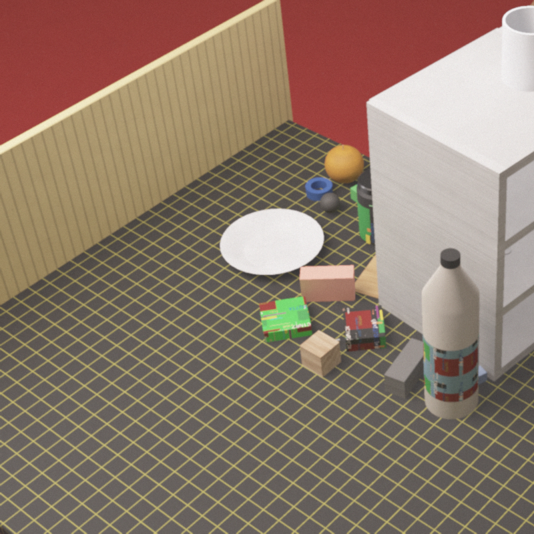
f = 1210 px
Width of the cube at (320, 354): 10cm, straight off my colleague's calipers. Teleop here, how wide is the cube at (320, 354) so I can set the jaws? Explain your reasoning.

Real size = 10.0 cm (your figure)
So the width is 10.0 cm.
